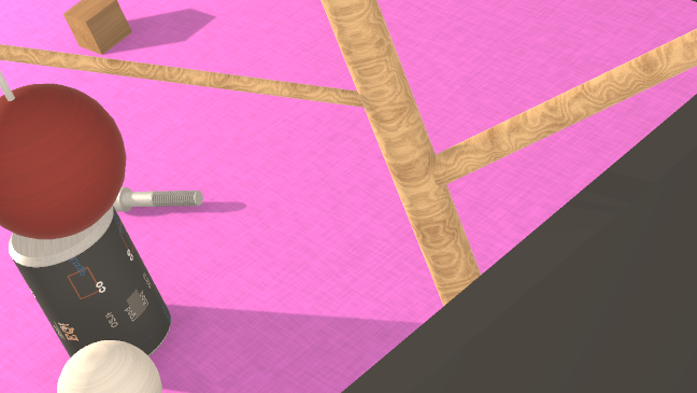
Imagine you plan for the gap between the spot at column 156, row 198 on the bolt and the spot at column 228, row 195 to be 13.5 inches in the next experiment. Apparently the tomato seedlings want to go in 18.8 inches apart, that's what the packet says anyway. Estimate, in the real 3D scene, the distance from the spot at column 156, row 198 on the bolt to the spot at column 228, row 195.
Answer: 2.2 inches
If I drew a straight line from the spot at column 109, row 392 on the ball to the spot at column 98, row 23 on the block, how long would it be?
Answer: 20.5 inches
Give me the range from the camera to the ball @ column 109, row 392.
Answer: 44.8 inches
